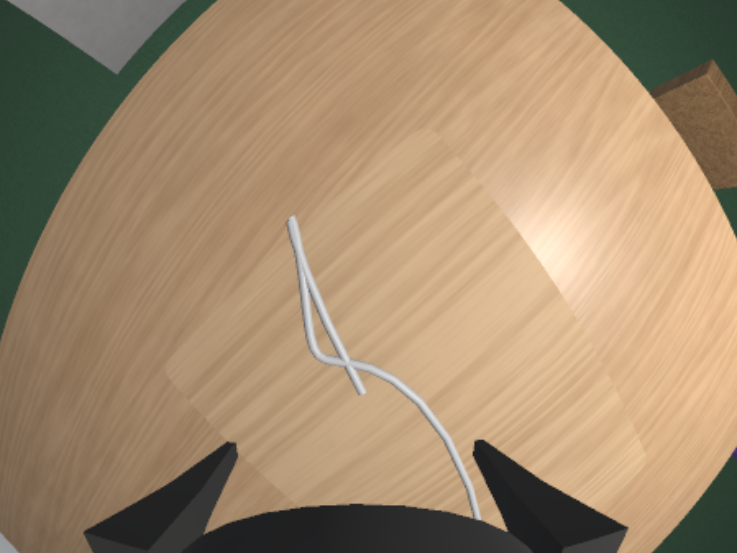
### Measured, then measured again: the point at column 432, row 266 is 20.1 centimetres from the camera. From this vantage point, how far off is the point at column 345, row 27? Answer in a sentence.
The camera is 19.5 centimetres from the point at column 345, row 27.

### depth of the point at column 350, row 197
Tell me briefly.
19.8 centimetres from the camera.

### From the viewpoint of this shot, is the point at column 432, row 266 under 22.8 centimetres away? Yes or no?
Yes

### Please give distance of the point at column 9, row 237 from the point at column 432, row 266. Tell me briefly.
141.9 centimetres

